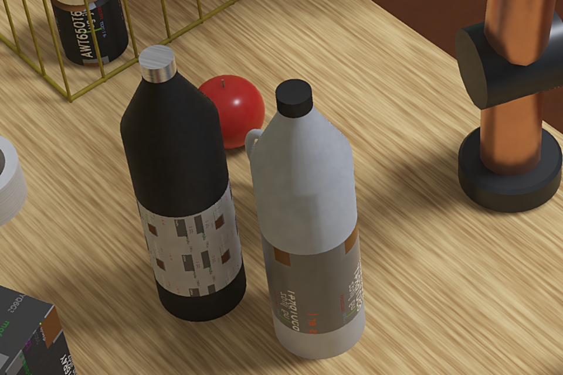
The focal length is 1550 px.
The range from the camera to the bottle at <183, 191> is 136 cm.
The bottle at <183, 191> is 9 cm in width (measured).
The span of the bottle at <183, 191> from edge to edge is 9 cm.
